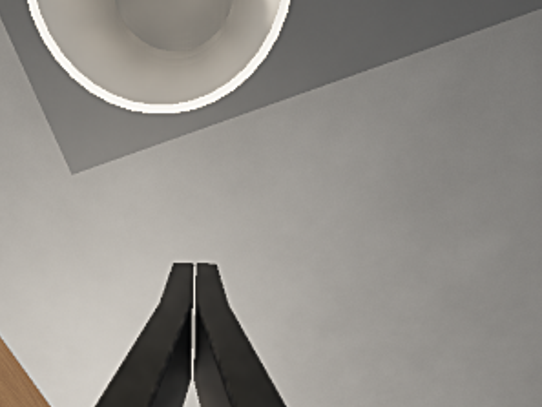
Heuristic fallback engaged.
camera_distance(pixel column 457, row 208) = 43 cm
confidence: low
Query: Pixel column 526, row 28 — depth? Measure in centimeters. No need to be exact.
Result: Looks like 30 cm.
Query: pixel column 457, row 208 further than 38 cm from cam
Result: No.
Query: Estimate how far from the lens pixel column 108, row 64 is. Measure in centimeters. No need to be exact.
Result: Estimated at 22 cm.
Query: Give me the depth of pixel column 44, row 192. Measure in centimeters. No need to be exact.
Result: Somewhere near 30 cm.
